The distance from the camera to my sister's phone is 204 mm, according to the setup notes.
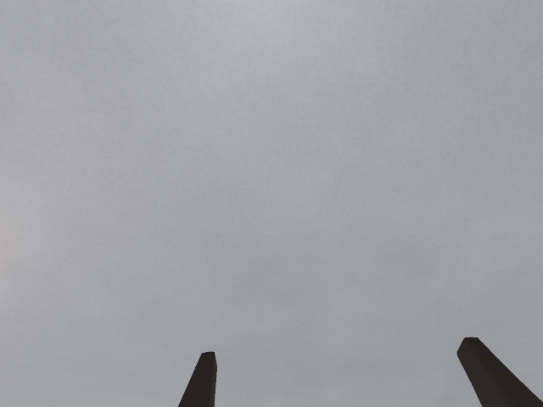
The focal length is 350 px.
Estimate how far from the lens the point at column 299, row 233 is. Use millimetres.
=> Around 85 mm.
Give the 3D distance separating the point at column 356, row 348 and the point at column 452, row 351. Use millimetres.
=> Estimated: 33 mm.
